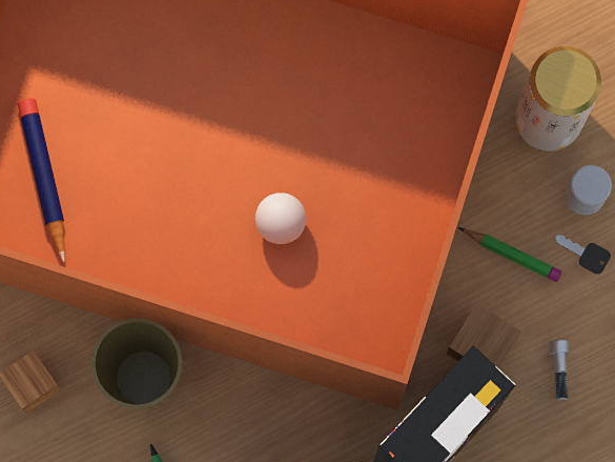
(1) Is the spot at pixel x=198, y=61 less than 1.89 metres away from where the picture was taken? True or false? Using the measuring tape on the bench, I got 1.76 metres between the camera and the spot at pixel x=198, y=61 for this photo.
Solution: true
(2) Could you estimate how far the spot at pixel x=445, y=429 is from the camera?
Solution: about 1.58 metres
